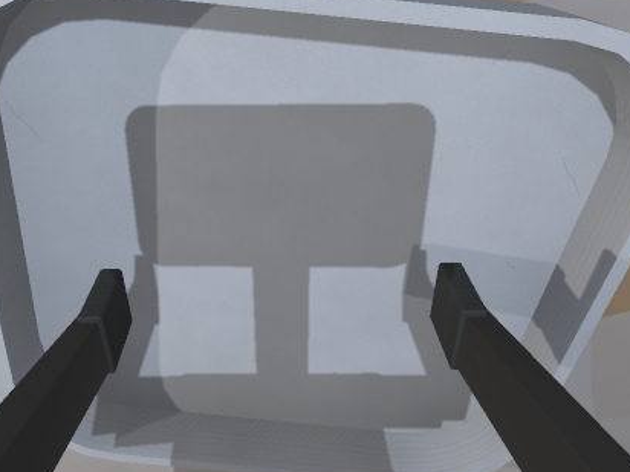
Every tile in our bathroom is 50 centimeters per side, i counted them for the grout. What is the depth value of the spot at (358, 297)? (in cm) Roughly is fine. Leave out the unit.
19
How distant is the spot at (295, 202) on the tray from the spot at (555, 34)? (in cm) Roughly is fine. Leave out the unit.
8
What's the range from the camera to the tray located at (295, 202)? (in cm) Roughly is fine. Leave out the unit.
16
